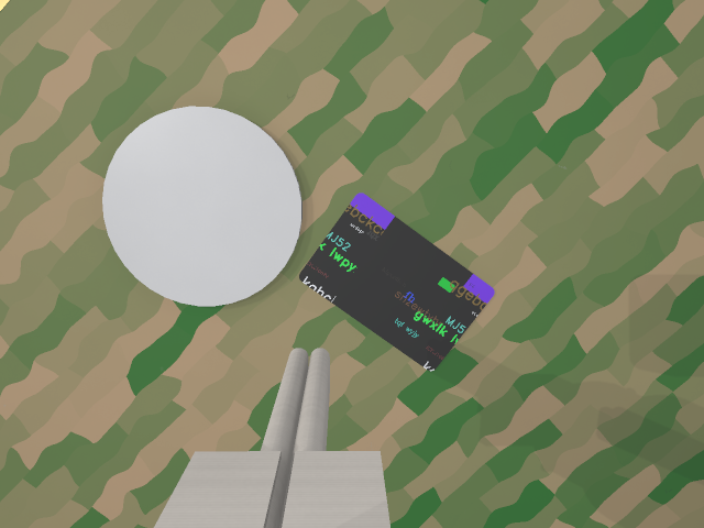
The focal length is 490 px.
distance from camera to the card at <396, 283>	0.245 m
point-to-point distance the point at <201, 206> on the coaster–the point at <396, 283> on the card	0.103 m
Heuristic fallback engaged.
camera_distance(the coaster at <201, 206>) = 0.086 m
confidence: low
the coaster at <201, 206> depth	0.236 m
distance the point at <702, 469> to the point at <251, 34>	0.323 m
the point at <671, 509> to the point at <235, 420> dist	0.242 m
